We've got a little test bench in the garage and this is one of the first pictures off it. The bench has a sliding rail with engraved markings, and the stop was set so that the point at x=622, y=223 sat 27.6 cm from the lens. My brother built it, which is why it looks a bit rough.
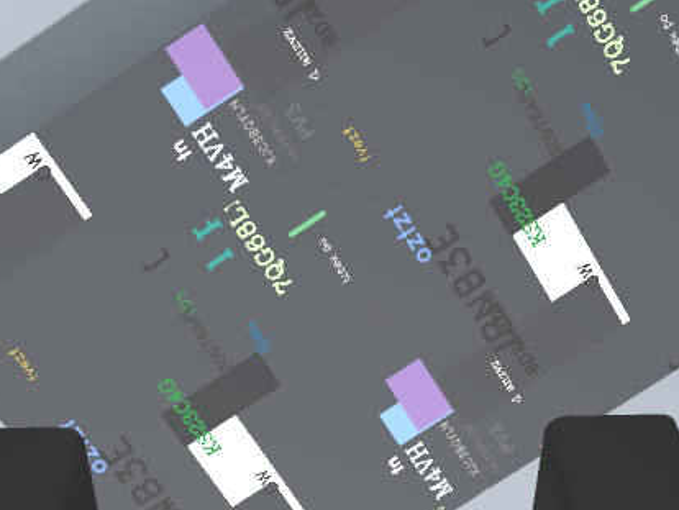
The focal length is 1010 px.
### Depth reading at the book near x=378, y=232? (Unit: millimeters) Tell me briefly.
It's 268 mm away.

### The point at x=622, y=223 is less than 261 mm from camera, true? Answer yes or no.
No

